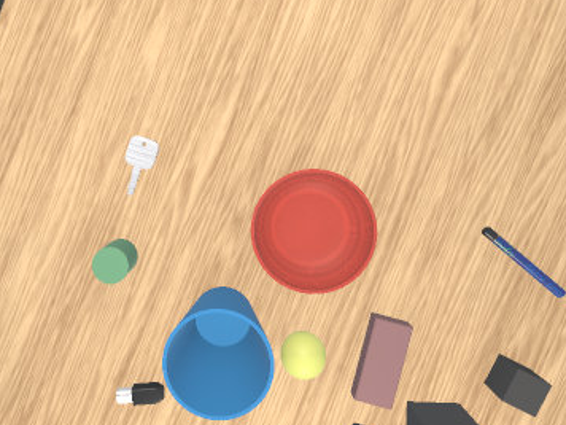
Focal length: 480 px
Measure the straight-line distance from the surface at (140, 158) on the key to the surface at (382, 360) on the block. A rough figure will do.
~28cm
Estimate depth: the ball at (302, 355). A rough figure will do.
~43cm
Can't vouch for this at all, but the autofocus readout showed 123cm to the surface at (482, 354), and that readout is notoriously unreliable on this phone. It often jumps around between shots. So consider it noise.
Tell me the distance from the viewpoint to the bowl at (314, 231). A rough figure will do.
~45cm
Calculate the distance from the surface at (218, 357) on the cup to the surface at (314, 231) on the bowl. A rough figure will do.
~14cm
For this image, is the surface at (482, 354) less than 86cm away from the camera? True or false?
true
